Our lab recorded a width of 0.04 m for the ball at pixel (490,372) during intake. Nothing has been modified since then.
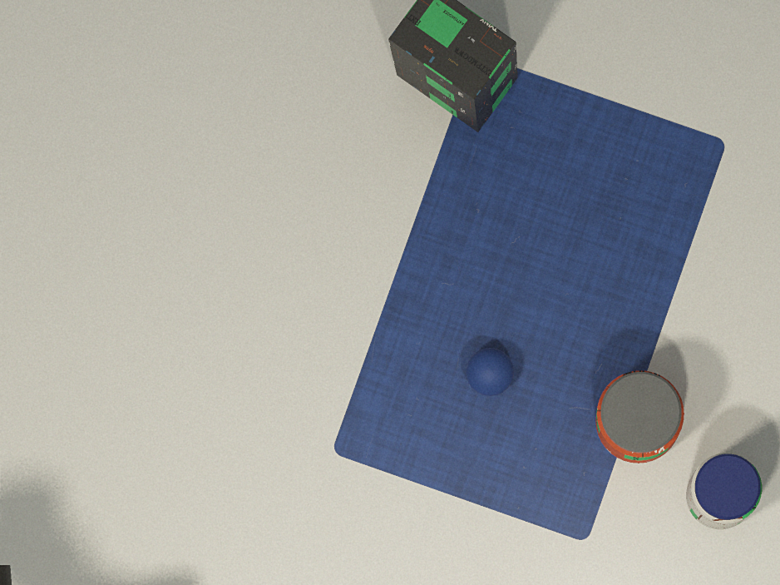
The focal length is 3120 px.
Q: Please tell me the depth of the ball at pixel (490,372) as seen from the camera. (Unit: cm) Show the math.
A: Physical size = 4.0 cm (your figure)
Edge pixels: (466, 371), (513, 371)
Size in the image = 513 - 466 = 47 px
Distance from the camera = focal length * physical size / size in the image = 3120 * 4.0 / 47 = 265.5 cm
